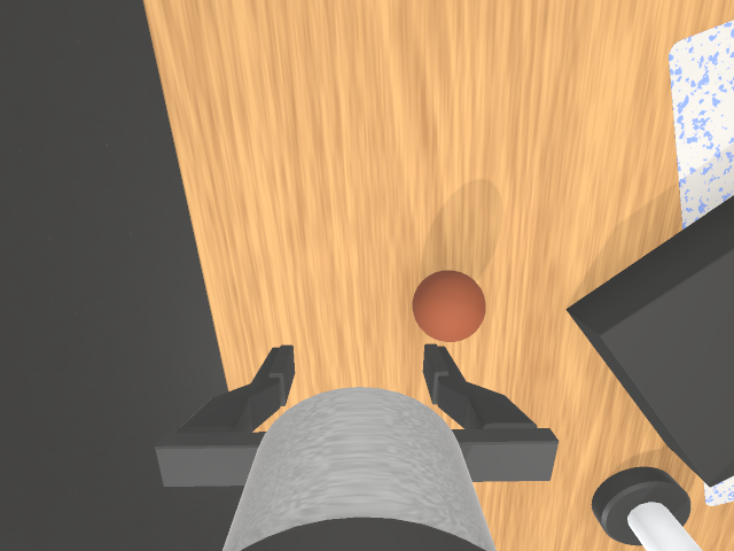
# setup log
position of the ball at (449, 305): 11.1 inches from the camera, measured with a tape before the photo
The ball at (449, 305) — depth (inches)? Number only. 11.1
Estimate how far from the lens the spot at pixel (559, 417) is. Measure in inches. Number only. 15.3
